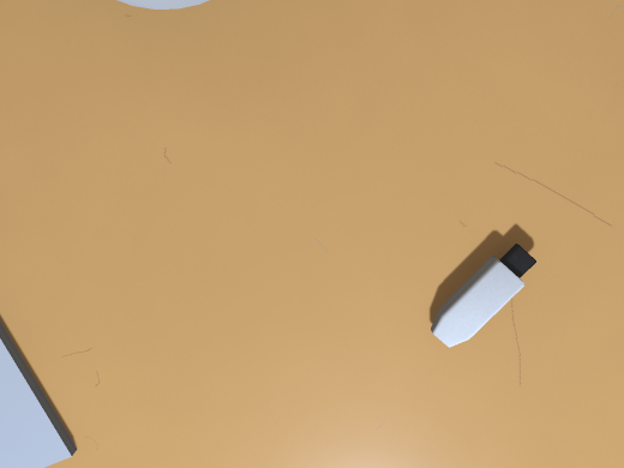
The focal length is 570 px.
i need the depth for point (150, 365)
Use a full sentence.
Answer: The camera sees point (150, 365) at a depth of 7.3 inches.
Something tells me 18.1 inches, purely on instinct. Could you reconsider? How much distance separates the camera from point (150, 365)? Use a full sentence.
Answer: The distance from the camera to point (150, 365) is 7.3 inches.
